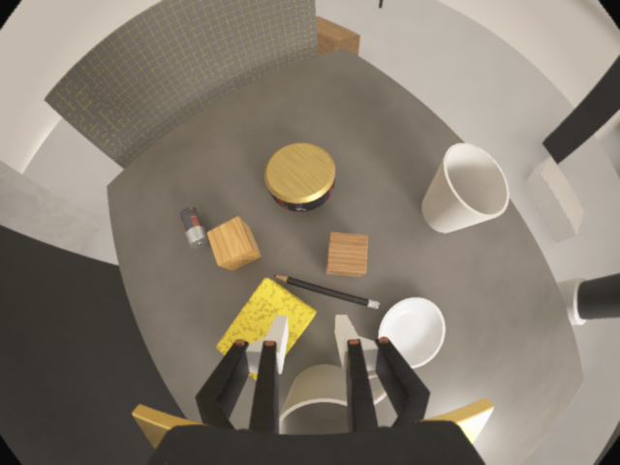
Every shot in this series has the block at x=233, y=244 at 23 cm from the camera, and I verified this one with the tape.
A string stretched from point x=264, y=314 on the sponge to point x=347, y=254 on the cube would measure 10 cm.
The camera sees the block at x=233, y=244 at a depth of 23 cm.
